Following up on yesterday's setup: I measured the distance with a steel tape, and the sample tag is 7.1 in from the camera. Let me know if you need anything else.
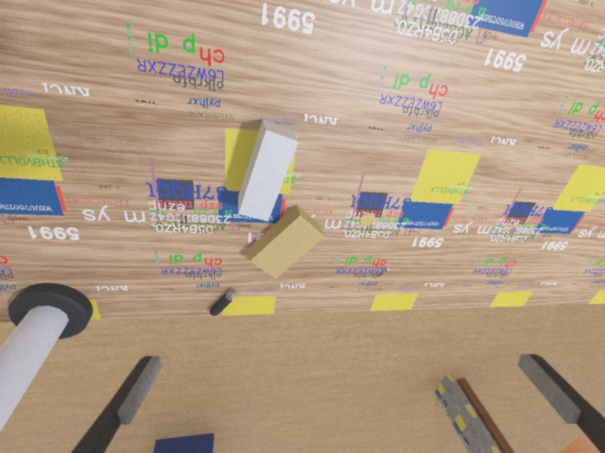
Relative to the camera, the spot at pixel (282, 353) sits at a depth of 79 in.
